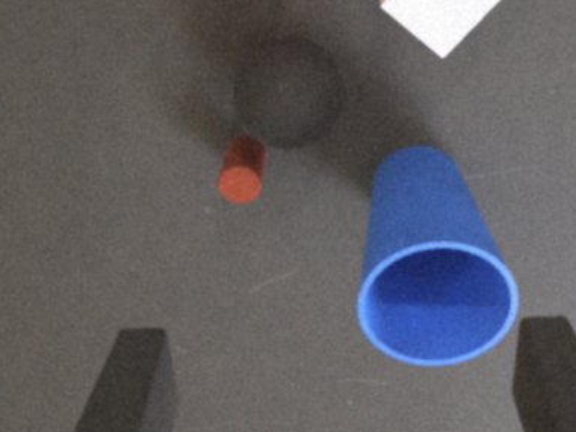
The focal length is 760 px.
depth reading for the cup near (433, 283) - 40.2 cm
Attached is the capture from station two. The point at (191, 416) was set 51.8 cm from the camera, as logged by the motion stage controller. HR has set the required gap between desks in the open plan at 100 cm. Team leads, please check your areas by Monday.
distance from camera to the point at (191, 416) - 51.8 cm
